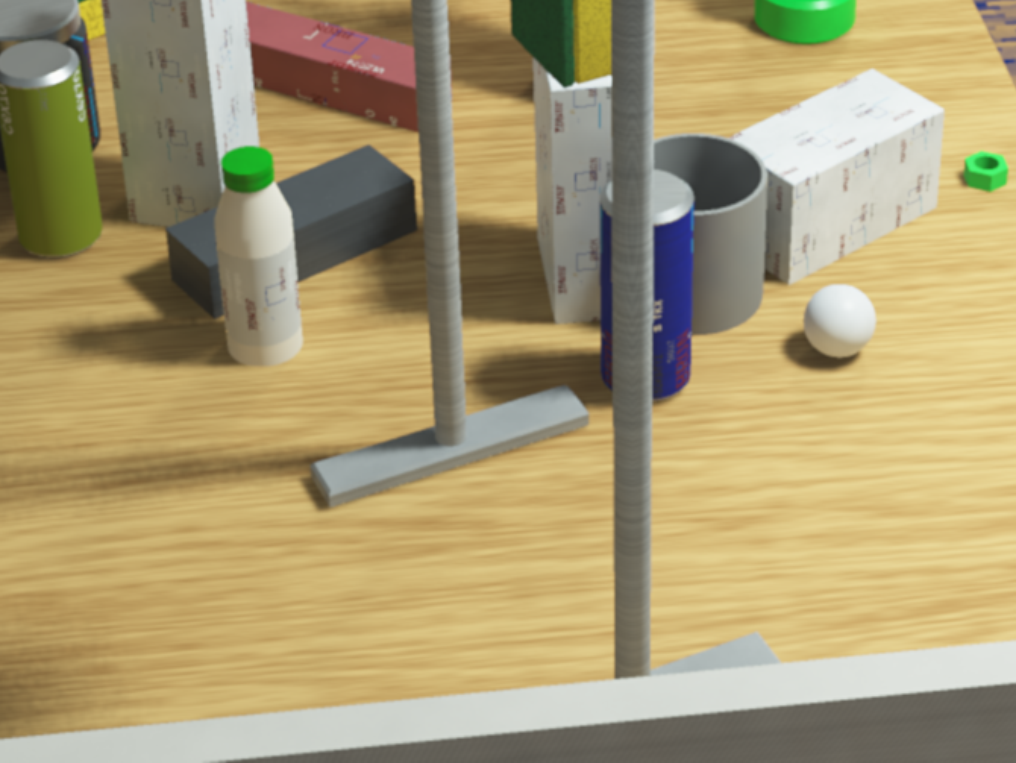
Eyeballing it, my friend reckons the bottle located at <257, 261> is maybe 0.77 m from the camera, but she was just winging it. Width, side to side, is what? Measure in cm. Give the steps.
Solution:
Distance from the camera ≈ 150.7 cm
Endpoints: (219, 260), (293, 252)
Span in pixels = sqrt((293 - 219)^2 + (260 - 252)^2) = 74 px
Focal length ≈ 2590 px
Actual span = distance from the camera * span in pixels / focal length = 150.7 * 74 / 2590 = 4.3 cm
